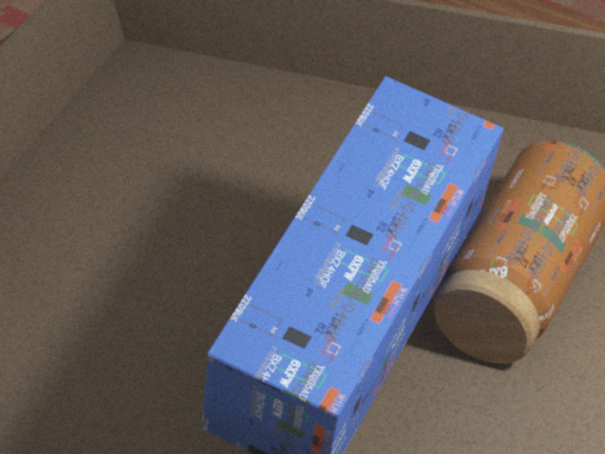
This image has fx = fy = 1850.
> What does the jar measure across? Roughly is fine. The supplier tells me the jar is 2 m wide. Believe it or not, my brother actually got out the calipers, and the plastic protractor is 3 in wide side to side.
Roughly 2 in. The 2 m figure must have the wrong number or unit.
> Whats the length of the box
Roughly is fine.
around 8 in
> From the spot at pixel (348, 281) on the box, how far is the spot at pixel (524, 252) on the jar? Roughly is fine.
around 5 in
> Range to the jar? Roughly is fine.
around 38 in
